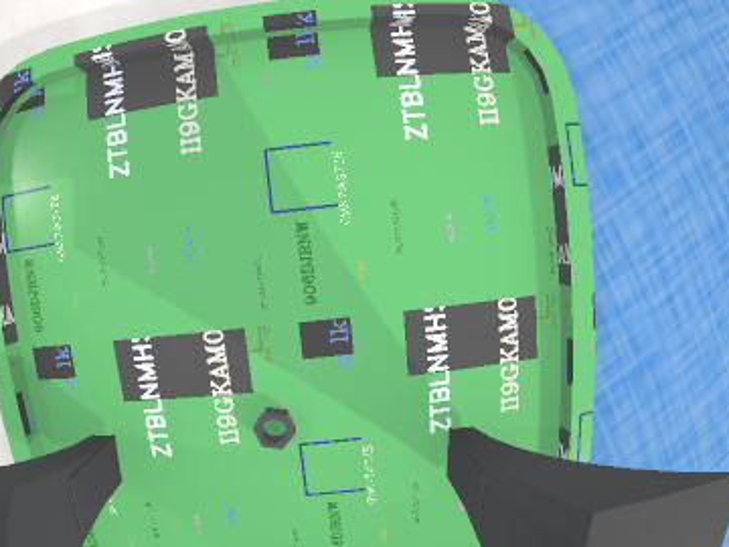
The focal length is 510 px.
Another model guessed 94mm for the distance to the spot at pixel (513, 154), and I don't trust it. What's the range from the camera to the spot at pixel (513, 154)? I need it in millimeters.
130
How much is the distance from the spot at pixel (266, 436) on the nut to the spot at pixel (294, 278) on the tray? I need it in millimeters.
42
